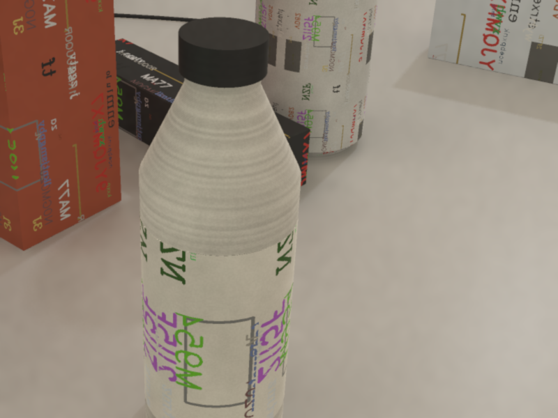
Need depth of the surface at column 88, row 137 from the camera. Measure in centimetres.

49.6 cm

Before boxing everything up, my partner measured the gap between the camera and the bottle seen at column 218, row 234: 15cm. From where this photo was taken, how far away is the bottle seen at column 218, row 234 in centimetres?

15 cm

